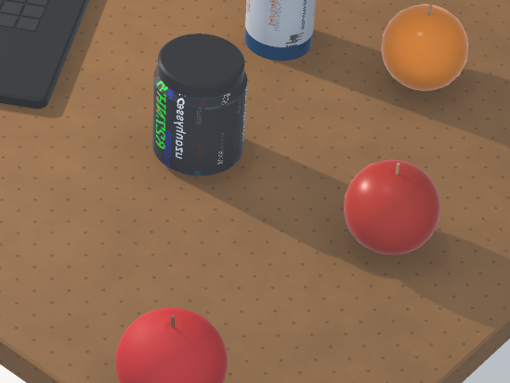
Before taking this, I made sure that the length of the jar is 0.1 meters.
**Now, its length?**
0.1 meters

